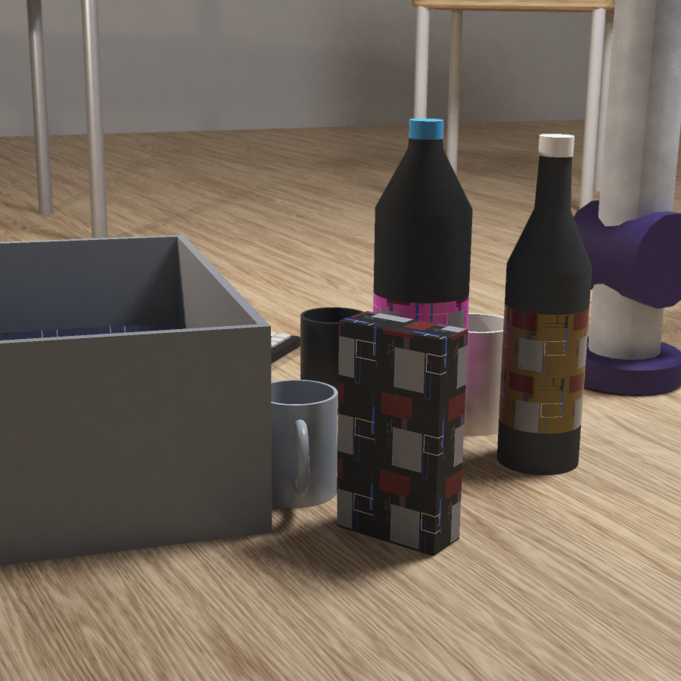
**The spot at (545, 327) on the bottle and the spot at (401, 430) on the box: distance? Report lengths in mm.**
204

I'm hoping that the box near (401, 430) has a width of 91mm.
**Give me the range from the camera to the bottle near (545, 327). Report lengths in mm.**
1008

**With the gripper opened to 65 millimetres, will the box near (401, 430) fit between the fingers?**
no

